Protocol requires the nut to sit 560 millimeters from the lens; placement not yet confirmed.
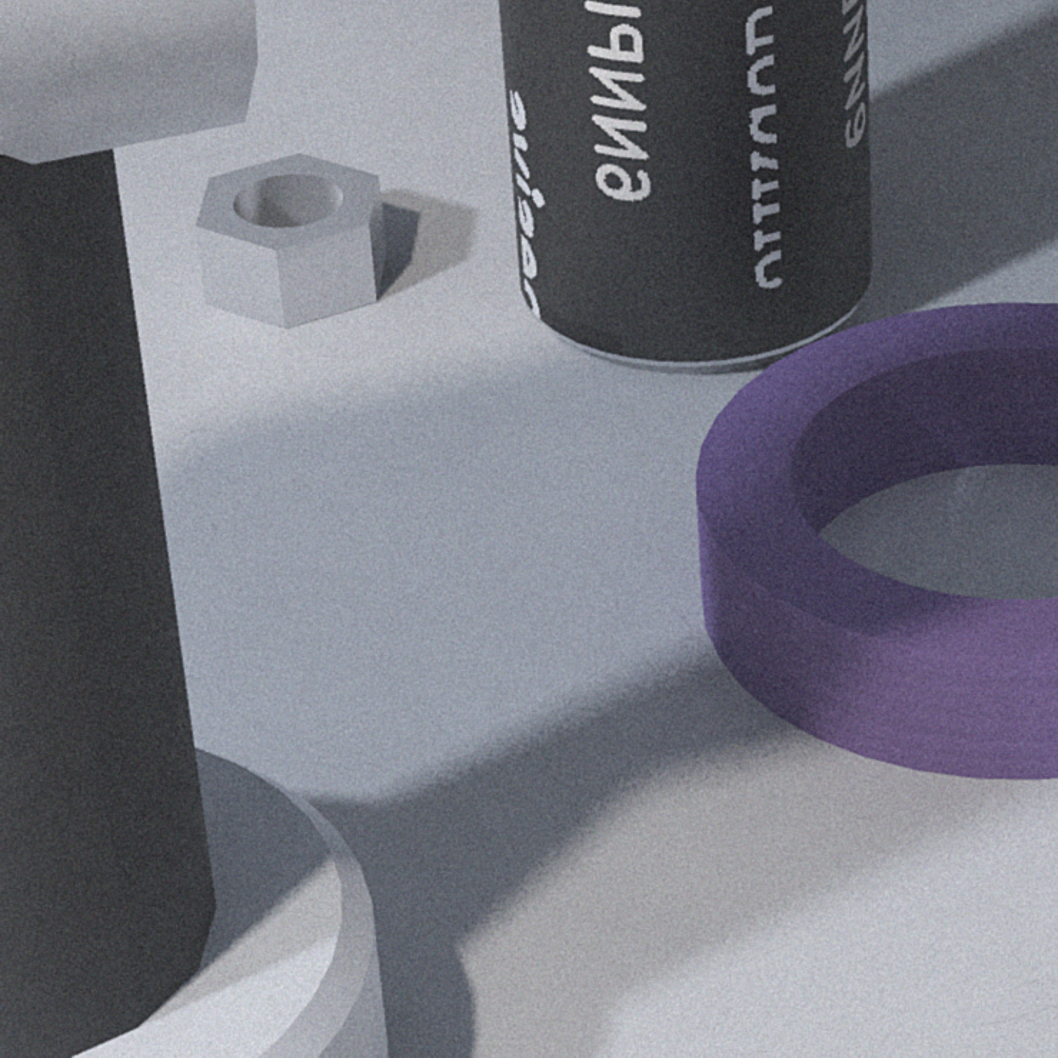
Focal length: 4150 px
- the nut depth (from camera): 763 millimeters
